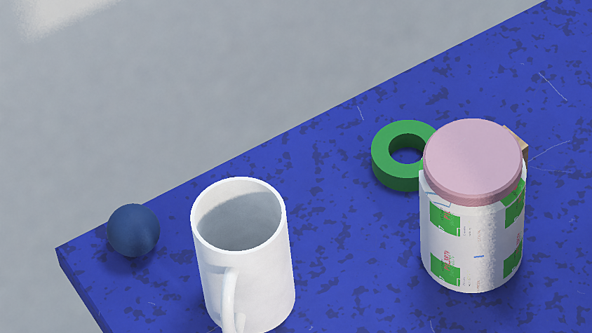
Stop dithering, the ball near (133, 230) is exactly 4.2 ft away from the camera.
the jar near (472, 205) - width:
0.2 ft
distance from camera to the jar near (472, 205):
4 ft
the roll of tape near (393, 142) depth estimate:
4.4 ft
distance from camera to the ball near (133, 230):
4.2 ft
